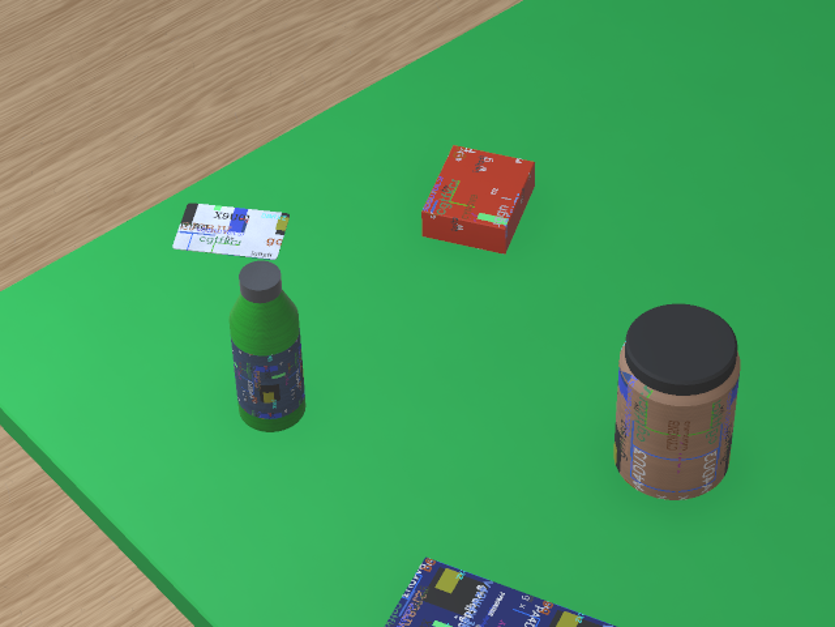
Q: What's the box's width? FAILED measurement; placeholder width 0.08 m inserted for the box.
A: roughly 0.07 m
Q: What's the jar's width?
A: roughly 0.08 m
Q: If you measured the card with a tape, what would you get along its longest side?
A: roughly 0.08 m
